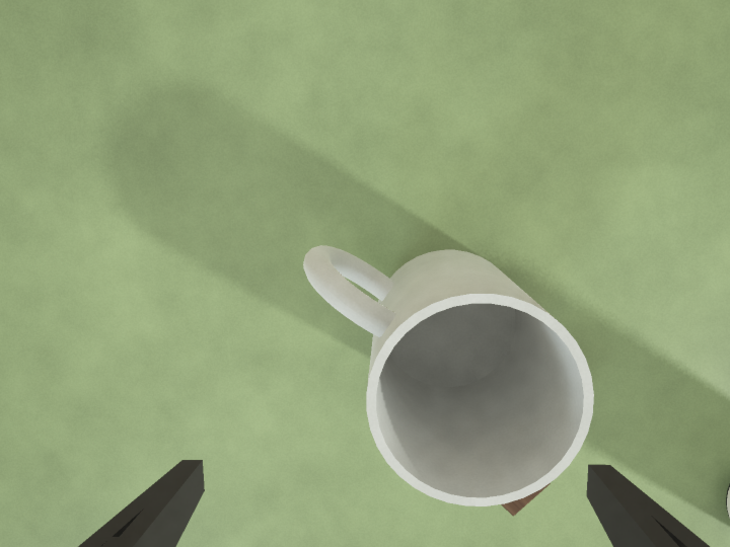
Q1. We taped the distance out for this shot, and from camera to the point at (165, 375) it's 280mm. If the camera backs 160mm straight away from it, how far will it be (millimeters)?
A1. 440mm

